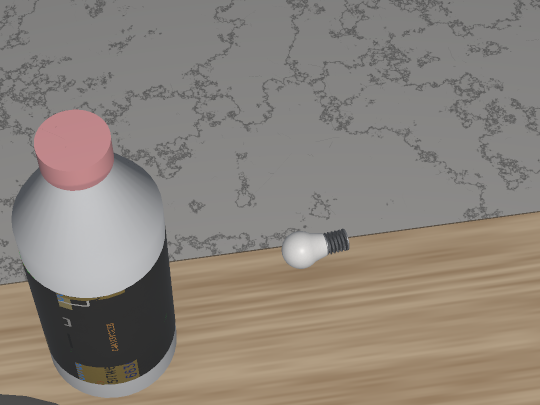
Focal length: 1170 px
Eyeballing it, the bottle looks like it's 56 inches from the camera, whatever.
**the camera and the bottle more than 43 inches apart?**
no

